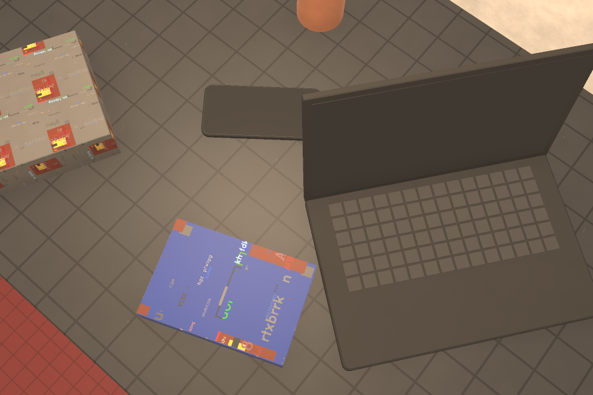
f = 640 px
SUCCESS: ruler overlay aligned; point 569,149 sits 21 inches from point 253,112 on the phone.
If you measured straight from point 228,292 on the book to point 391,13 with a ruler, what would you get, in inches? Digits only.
23.2
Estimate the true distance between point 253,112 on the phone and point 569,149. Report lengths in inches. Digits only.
21
